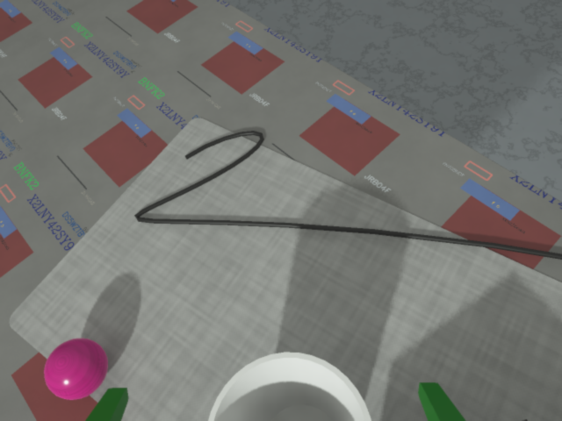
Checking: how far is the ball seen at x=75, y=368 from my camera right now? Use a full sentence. The camera depth at the ball seen at x=75, y=368 is 12 inches.
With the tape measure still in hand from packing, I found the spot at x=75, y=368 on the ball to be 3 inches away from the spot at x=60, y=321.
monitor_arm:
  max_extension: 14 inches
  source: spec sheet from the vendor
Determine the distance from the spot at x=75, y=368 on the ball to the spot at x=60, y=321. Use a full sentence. Taking depth into account, the spot at x=75, y=368 on the ball and the spot at x=60, y=321 are 3 inches apart.
